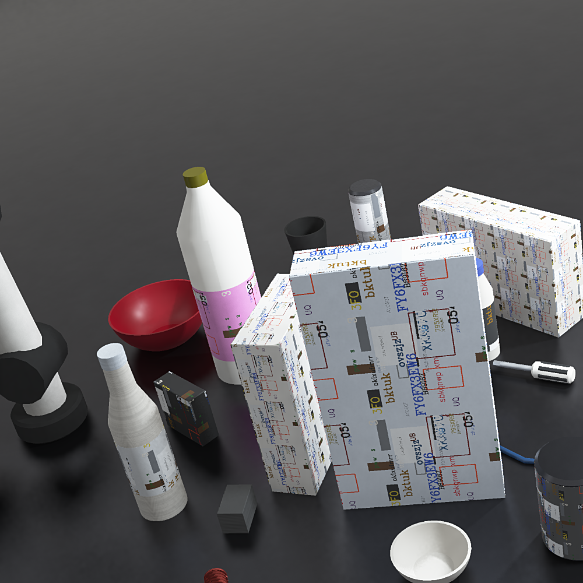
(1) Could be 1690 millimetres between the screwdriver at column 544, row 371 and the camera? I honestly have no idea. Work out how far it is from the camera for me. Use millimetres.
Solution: Around 1321 millimetres.
